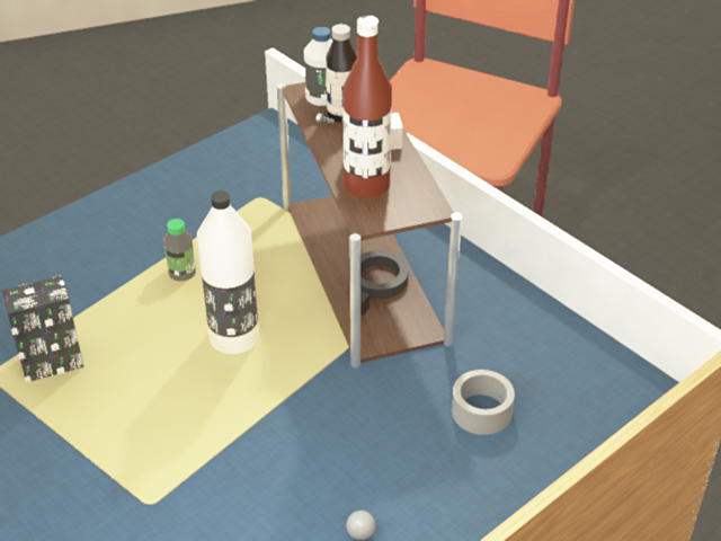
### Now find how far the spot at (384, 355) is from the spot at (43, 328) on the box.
0.57 metres.

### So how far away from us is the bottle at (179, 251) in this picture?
2.16 metres.

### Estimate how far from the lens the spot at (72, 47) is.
4.16 metres.

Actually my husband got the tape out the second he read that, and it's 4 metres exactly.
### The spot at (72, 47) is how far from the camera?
4 metres.

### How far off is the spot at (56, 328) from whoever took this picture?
1.9 metres.

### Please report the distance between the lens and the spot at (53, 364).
1.94 metres.

